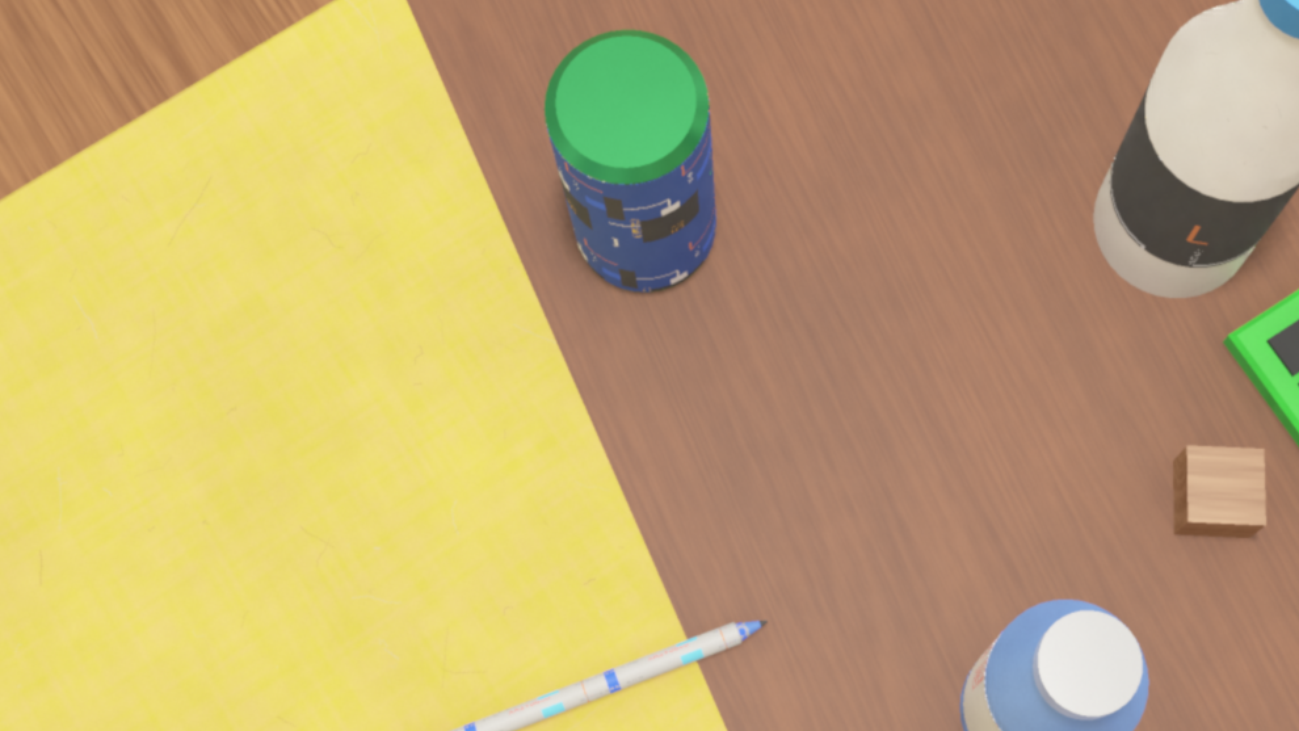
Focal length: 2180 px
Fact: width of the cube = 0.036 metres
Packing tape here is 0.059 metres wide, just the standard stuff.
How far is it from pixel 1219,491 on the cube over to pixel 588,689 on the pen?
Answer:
Approx. 0.268 metres.
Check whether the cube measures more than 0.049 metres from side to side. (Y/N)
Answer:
N.
